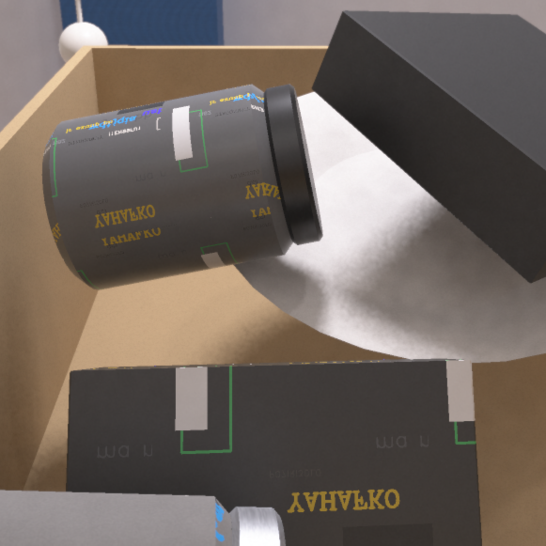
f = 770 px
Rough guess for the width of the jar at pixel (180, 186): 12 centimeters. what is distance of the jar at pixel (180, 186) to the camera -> Around 33.8 centimeters
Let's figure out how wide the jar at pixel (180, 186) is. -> Around 8.1 centimeters
